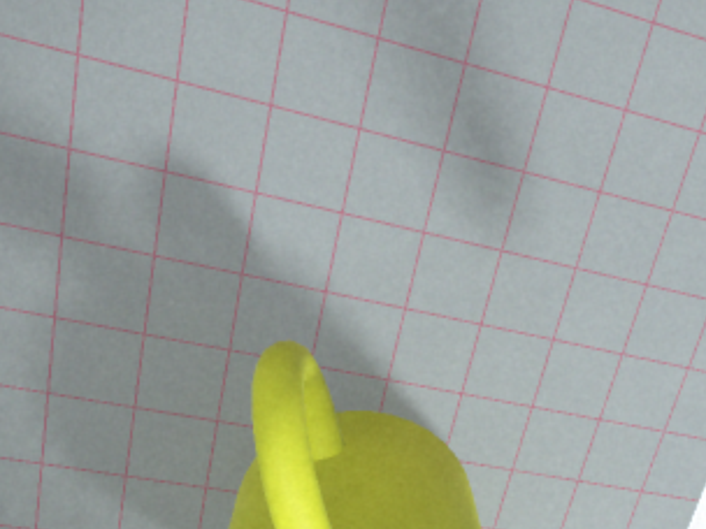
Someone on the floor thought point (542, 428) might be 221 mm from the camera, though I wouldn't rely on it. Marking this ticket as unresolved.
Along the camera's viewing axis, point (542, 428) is 219 mm out.
